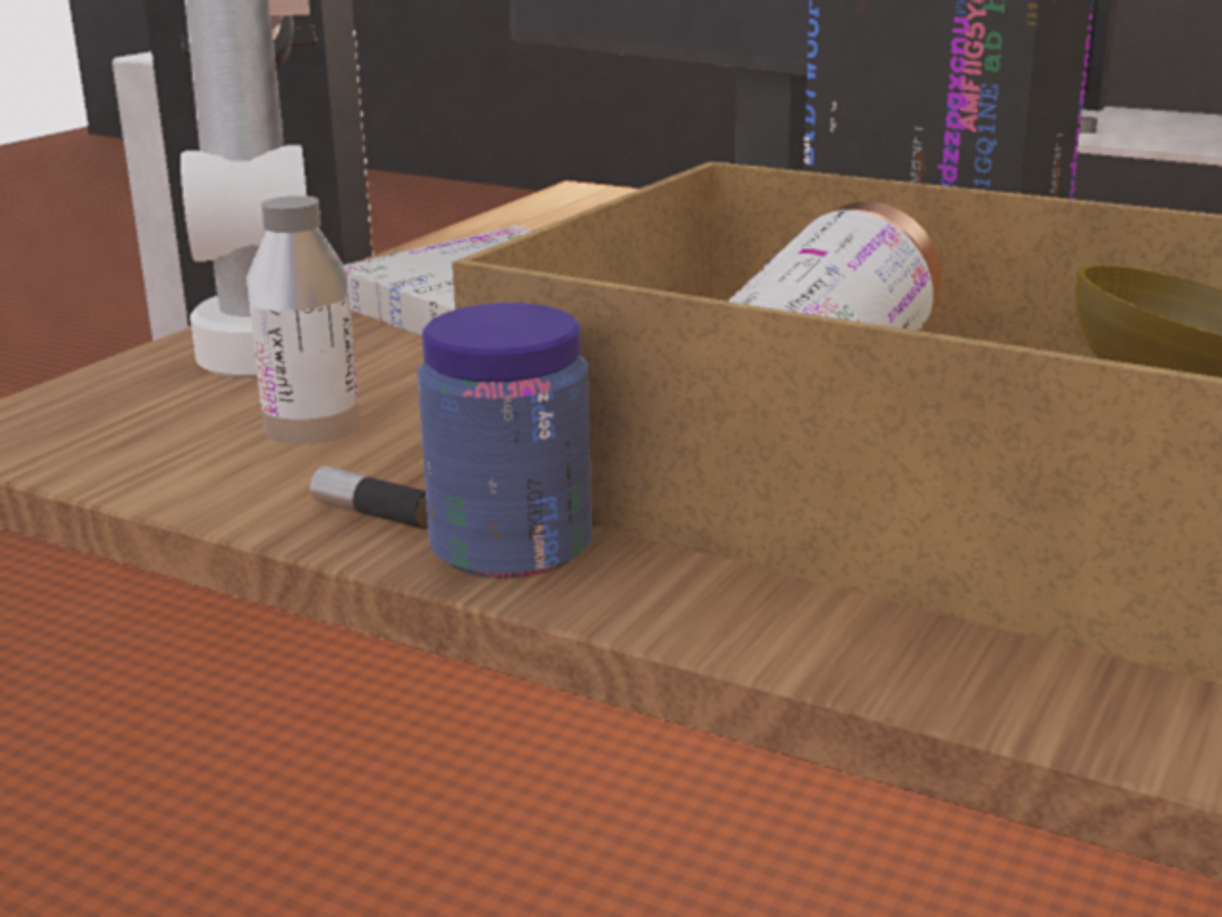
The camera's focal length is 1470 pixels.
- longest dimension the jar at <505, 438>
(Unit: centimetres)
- approx. 12.2cm
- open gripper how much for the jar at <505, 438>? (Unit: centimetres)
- approx. 7.3cm
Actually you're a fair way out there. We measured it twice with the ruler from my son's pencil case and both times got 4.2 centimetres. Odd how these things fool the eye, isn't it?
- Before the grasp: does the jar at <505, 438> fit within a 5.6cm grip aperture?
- yes
